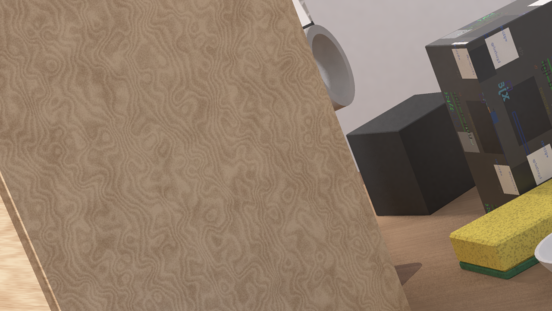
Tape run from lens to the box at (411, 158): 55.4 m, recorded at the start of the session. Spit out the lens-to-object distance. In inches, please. That 55.4 m doesn't fit this picture. I'd estimate 55.4 inches.
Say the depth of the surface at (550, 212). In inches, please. Around 47.5 inches
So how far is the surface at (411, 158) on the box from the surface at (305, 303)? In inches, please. Around 13.5 inches
